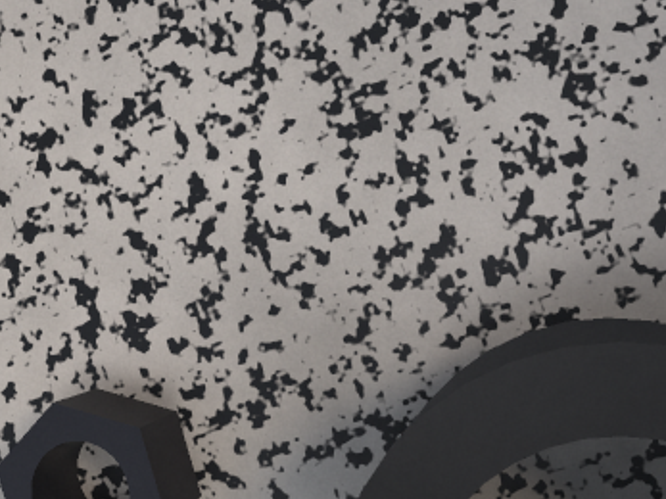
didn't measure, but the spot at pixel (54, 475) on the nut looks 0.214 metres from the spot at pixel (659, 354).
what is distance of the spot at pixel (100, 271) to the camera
It's 0.232 metres away.
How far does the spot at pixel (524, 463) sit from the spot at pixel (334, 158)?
Somewhere around 0.085 metres.
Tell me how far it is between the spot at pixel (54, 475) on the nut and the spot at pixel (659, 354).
Roughly 0.149 metres in a straight line.
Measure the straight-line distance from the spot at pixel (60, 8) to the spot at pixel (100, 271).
About 0.067 metres apart.
